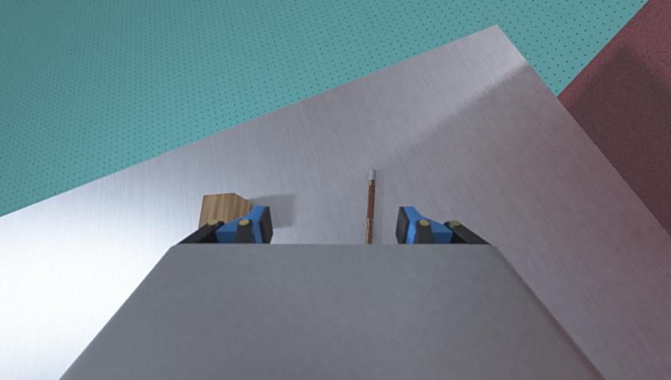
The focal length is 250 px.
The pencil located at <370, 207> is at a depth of 26.3 cm.
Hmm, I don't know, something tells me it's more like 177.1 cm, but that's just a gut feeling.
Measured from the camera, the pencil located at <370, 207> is 26.3 cm away.
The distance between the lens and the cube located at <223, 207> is 26.1 cm.
